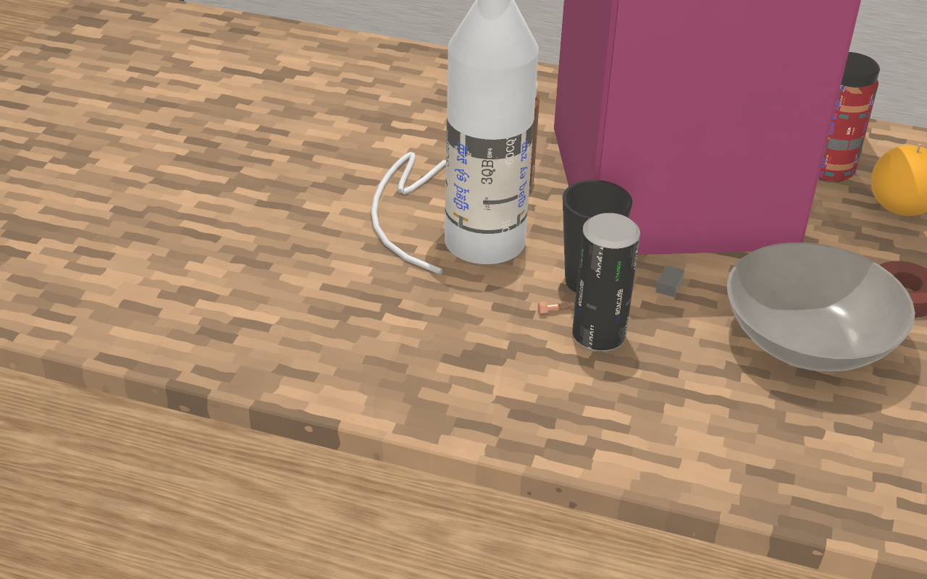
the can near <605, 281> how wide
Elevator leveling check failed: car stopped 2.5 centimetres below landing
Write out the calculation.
Distance ≈ 119.4 cm
Edges: (578, 278), (632, 285)
Span in the image = √((632 − 578)² + (285 − 278)²) = 54 px
Focal length ≈ 1270 px
Actual span = distance × span in the image ÷ focal length = 119.4 × 54 ÷ 1270 = 5.1 cm
